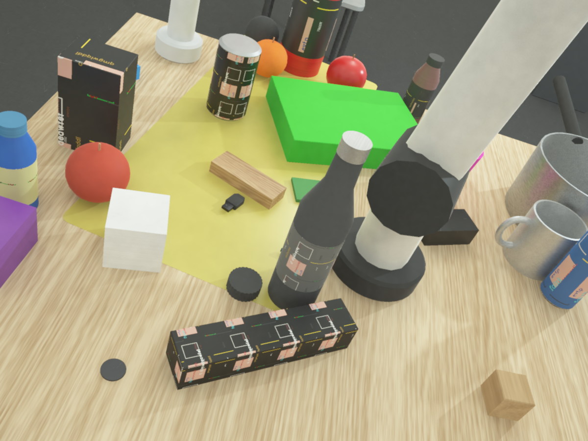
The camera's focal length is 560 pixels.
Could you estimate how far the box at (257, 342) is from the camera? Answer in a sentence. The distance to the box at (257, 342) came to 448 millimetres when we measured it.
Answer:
The z-distance from the camera to the box at (257, 342) is 448 millimetres.
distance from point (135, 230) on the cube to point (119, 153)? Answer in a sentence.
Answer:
Measured in 3D, the distance from point (135, 230) on the cube to point (119, 153) is 104 millimetres.
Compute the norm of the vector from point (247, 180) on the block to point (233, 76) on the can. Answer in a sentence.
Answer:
Point (247, 180) on the block and point (233, 76) on the can are 141 millimetres apart.
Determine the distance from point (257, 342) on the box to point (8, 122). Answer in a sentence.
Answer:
The segment joining point (257, 342) on the box and point (8, 122) has a length of 274 millimetres.
